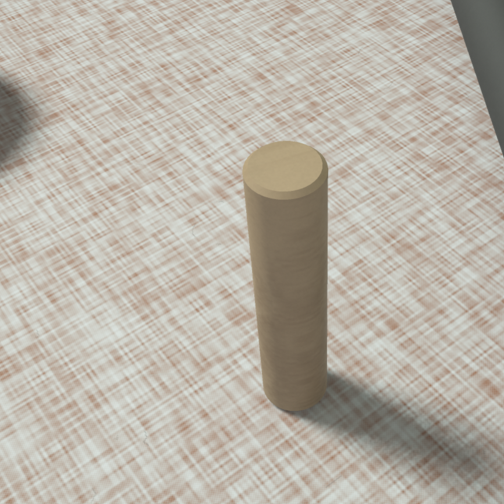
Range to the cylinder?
18.7 cm from the camera.

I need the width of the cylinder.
Something like 1.7 cm.

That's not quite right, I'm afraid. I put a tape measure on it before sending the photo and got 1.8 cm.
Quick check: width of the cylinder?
That's given as 1.8 cm.

